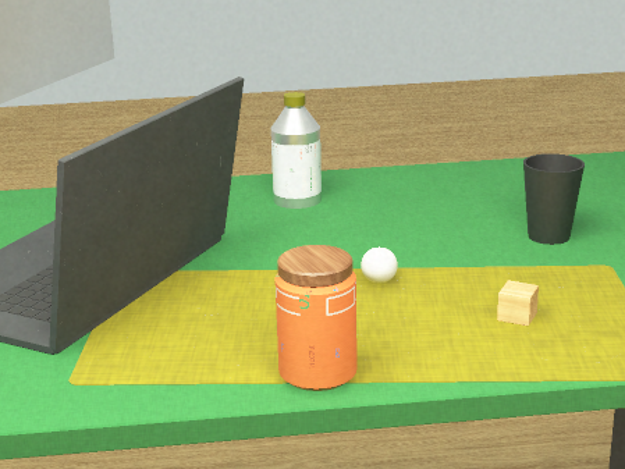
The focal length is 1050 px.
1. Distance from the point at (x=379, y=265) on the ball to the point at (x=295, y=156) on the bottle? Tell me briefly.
That's roughly 29.5 cm.
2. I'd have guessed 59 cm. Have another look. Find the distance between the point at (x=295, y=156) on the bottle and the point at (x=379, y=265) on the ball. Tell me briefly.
approx 29.5 cm
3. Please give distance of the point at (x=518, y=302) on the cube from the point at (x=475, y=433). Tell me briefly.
Around 150 cm, point to point.
